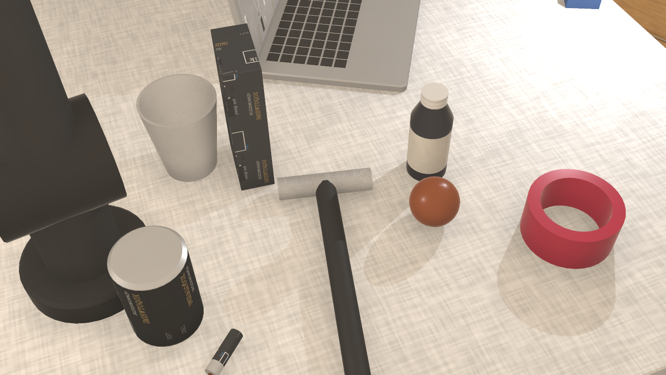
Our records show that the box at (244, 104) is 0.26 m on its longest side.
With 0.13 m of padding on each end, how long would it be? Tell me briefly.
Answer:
It works out to 0.52 m.
